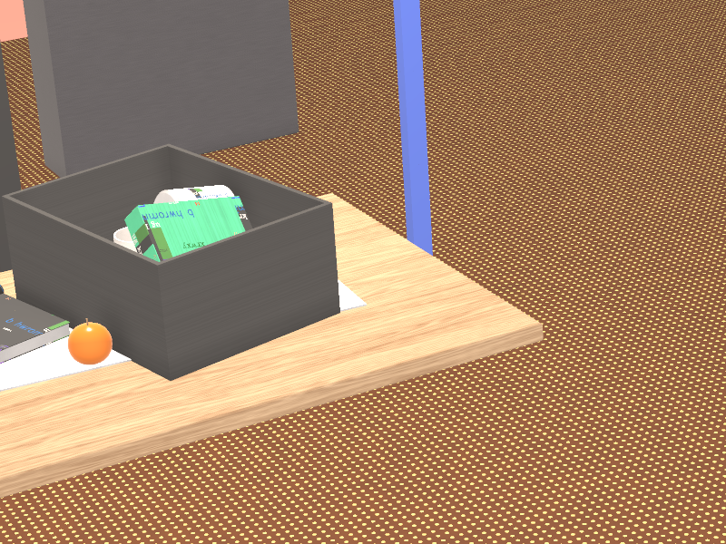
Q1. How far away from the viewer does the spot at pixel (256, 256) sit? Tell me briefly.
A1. Around 2.6 metres.

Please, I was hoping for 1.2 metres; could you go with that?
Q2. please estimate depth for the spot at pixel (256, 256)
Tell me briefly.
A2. Close to 2.6 metres.

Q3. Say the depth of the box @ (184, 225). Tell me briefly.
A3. Roughly 2.66 metres.

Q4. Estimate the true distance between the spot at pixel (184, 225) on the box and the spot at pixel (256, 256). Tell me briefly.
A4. ~0.12 metres

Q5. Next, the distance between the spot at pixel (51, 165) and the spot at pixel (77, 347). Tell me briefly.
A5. Roughly 3.32 metres.

